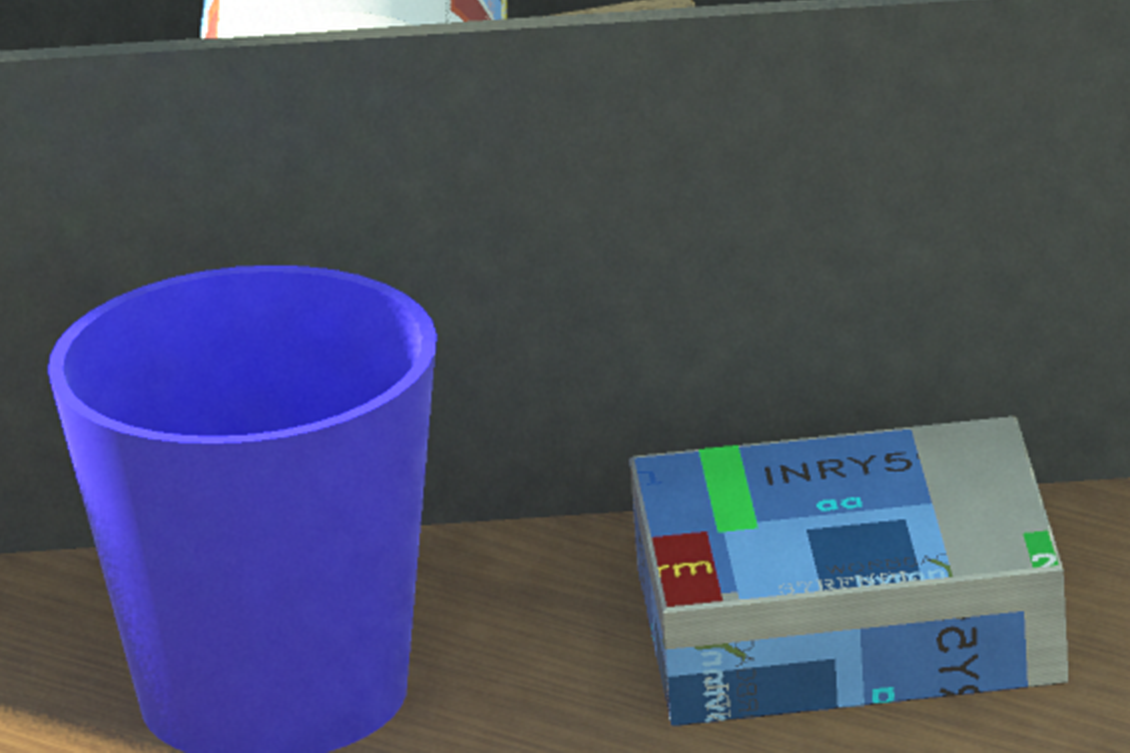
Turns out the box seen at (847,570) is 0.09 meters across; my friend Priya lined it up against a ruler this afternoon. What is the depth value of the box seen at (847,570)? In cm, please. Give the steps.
Actual size ~ 9.0 cm (your figure)
Edge pixels: (644, 592), (1055, 549)
Apparent size = sqrt((1055 - 644)**2 + (592 - 549)**2) = 413 px
Focal length ~ 8650 px
Distance = focal length * actual size / apparent size = 8650 * 9.0 / 413 = 188.5 cm
